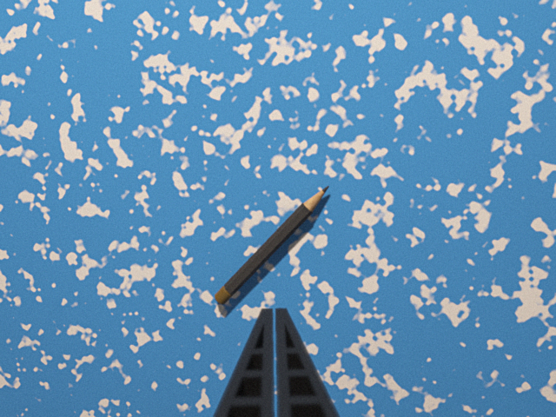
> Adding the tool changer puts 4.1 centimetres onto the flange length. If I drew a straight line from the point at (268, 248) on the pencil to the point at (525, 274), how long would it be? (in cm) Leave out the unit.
13.2
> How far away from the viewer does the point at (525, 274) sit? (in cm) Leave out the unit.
25.1
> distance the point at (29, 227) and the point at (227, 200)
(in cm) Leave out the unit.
11.9
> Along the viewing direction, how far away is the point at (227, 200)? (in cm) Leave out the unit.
26.6
